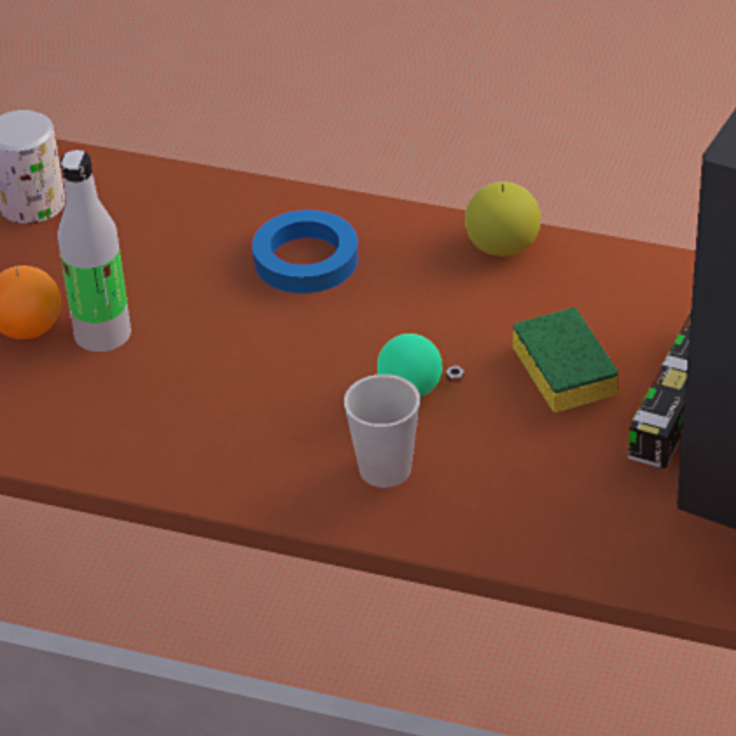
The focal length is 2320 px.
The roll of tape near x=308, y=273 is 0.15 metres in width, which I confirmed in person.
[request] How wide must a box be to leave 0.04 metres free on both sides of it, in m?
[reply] 0.23 metres
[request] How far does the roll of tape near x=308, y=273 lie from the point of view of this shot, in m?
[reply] roughly 3.34 metres
